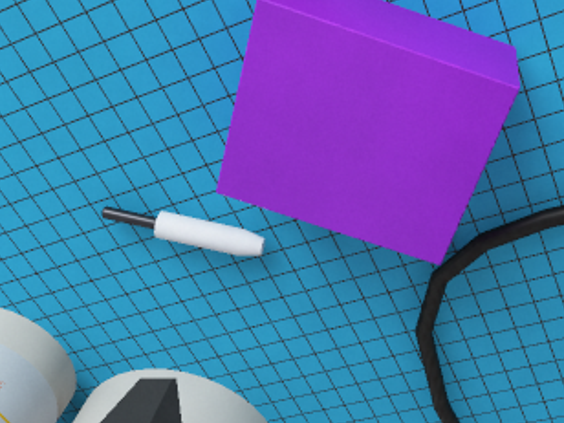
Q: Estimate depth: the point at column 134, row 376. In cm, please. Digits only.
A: 28
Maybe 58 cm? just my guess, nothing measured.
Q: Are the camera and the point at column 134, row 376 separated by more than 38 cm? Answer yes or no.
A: No.
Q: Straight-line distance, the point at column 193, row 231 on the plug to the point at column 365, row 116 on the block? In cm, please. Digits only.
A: 8
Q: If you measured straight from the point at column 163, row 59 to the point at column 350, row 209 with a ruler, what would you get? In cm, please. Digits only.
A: 7
